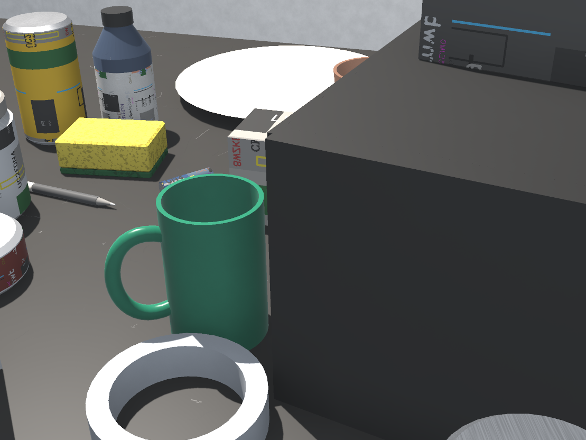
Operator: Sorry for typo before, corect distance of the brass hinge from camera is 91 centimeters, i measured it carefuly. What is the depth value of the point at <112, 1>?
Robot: The depth is 399 centimeters.
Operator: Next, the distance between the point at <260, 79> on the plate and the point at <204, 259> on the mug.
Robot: Approximately 52.1 centimeters.
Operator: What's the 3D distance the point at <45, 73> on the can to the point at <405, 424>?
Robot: ~50.9 centimeters
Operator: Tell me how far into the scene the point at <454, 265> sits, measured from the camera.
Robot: About 33.9 centimeters.
